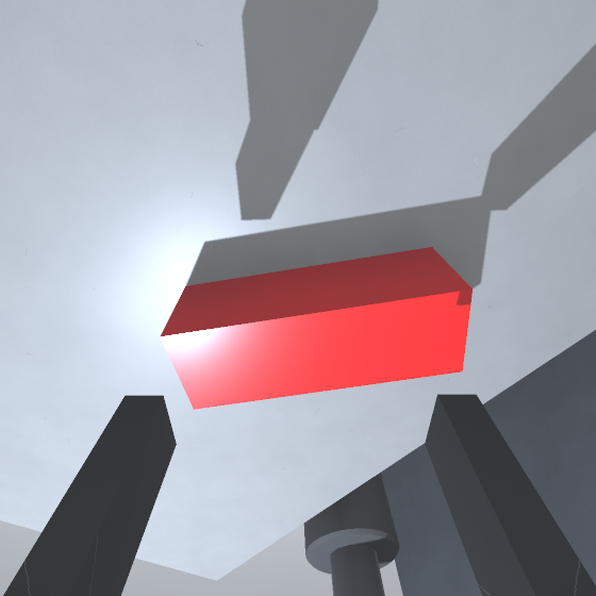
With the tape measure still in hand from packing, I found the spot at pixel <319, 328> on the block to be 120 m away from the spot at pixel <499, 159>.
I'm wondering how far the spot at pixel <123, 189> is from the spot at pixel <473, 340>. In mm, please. 218 millimeters
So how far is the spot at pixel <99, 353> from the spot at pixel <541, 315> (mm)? 275 millimeters
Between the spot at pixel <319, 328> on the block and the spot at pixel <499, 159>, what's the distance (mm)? That 120 m doesn't fit this picture. I'd estimate 117 millimeters.
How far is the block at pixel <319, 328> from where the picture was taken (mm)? 152 millimeters
